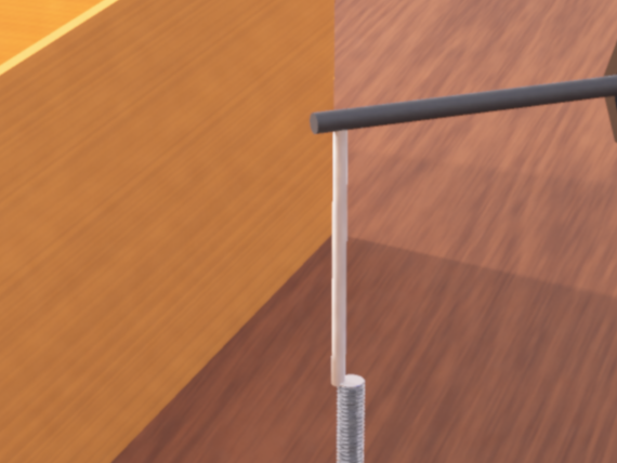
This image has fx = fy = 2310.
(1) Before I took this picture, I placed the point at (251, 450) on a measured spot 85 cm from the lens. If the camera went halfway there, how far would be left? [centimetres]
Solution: 42.5
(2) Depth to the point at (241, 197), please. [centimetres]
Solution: 92.9
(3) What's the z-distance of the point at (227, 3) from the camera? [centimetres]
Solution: 88.7
